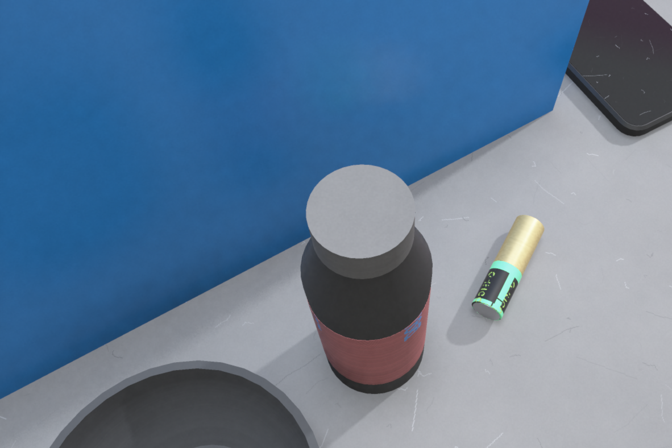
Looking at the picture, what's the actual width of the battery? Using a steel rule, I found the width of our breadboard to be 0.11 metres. 0.014 metres
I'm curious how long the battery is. 0.052 metres
